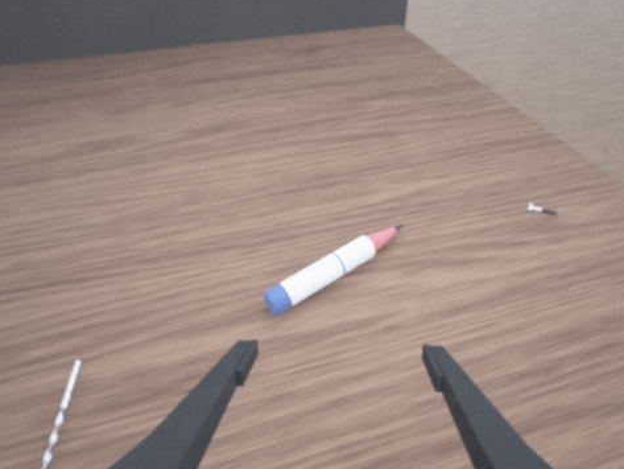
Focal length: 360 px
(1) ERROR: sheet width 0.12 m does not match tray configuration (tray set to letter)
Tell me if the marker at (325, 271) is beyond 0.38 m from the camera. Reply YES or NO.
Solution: NO.
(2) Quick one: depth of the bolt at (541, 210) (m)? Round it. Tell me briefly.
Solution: The camera sees the bolt at (541, 210) at a depth of 0.3 m.
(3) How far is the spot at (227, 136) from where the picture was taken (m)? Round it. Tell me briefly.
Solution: Measured from the camera, the spot at (227, 136) is 0.42 m away.
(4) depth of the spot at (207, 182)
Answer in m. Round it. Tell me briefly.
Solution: The distance between the lens and the spot at (207, 182) is 0.36 m.
